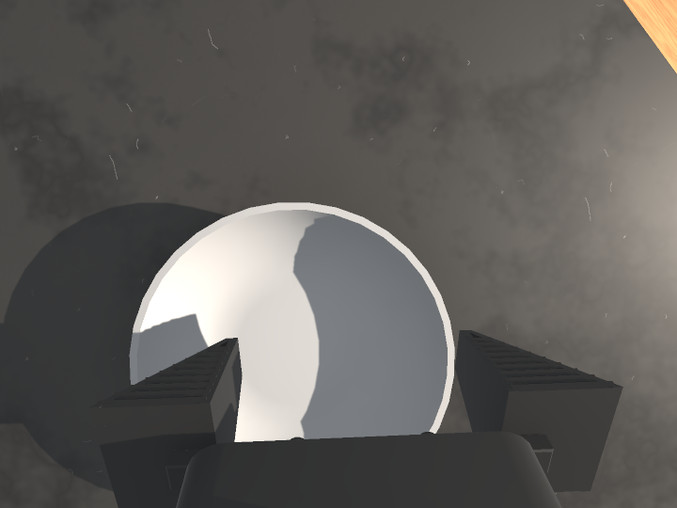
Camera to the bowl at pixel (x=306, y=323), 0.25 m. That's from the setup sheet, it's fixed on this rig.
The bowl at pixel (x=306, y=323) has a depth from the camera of 0.25 m.
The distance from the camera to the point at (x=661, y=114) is 0.256 m.
